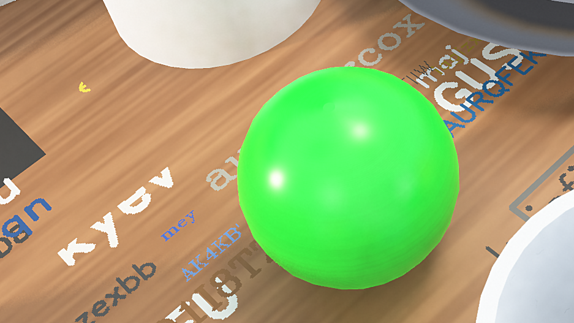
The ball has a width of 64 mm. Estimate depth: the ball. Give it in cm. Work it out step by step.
Real size: about 6.4 cm (from the question)
Edge pixels: (238, 181), (459, 174)
Size in the image = sqrt((459 - 238)^2 + (181 - 174)^2) = 221 px
Focal length: about 1080 px
Depth = focal length * real size / size in the image = 1080 * 6.4 / 221 = 31.3 cm
